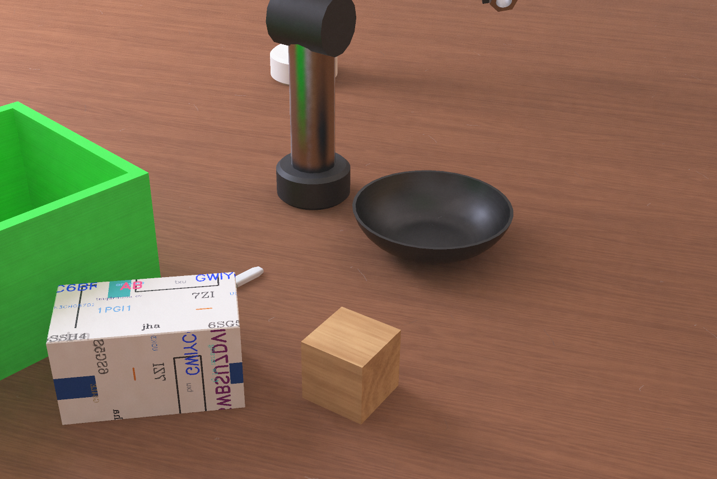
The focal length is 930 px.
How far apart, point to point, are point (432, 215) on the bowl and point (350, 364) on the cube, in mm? 299 mm
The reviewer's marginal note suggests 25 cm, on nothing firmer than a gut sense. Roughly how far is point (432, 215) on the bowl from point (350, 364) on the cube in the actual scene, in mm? 299 mm
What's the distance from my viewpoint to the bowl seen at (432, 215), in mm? 903 mm
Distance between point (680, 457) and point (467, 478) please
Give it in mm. 150 mm
